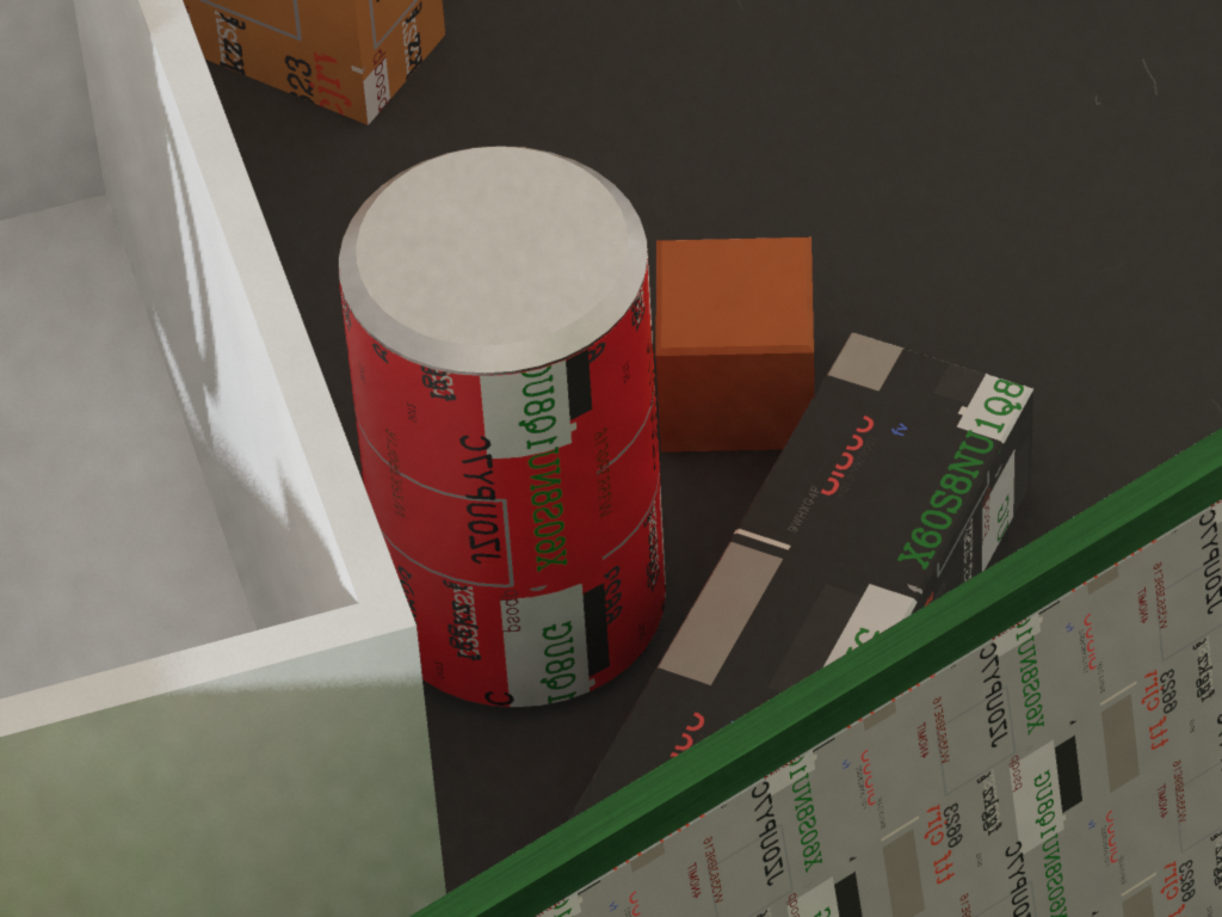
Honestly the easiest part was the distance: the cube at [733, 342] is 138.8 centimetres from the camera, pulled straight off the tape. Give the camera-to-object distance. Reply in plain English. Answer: Measured from the camera, the cube at [733, 342] is 138.8 centimetres away.
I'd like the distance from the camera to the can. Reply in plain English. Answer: Seen from the camera, the can lies at a depth of 127.3 centimetres.
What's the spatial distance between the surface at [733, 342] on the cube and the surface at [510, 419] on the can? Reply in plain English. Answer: The 3D distance between the surface at [733, 342] on the cube and the surface at [510, 419] on the can comes to 13 centimetres.
